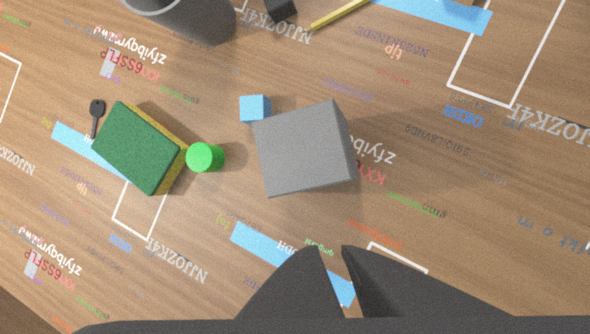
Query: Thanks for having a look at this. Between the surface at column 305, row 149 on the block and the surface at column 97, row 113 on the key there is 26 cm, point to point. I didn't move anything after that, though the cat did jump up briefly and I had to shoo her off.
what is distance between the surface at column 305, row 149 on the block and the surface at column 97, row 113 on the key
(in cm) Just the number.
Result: 26
